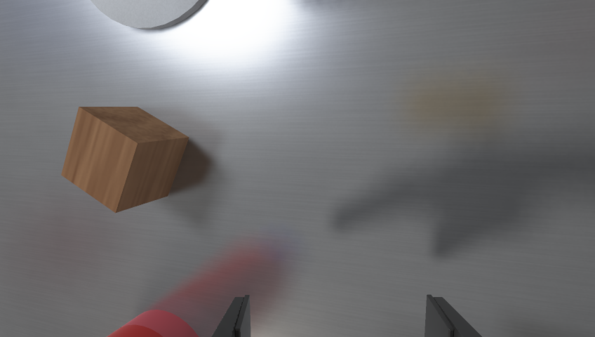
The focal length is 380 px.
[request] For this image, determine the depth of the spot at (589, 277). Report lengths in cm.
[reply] 12.6cm
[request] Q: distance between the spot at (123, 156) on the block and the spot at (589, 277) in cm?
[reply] 17cm
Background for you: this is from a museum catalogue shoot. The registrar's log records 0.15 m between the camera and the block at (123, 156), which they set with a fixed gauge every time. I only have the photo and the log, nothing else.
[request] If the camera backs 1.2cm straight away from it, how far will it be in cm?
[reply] 16.2cm
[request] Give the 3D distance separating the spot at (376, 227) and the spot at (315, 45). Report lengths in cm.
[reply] 7.5cm
